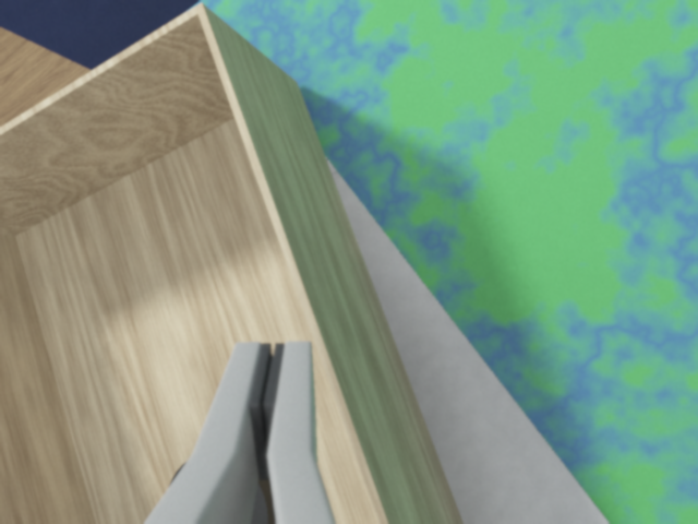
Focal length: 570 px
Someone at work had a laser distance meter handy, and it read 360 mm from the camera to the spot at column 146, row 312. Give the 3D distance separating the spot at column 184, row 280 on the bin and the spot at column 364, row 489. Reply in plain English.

Straight line: 163 mm.

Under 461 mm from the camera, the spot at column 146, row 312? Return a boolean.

True

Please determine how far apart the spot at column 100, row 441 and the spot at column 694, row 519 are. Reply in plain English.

Straight line: 337 mm.

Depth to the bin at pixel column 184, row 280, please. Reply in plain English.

352 mm from the camera.

